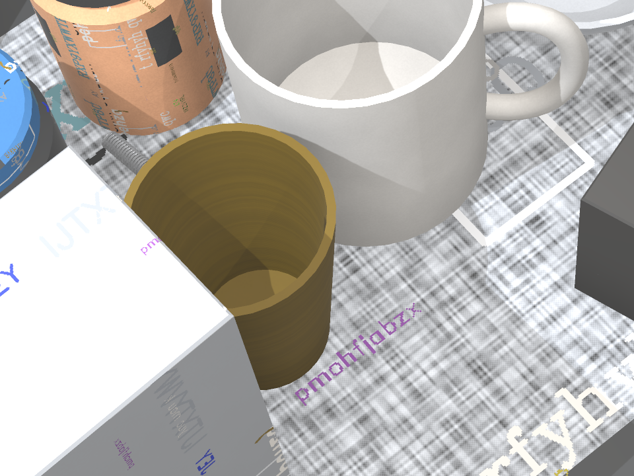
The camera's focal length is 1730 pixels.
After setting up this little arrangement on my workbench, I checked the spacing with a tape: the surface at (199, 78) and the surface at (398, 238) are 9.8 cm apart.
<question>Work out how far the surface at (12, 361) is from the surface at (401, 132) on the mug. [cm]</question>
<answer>19 centimetres</answer>
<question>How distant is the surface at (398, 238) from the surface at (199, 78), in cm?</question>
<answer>9.8 centimetres</answer>
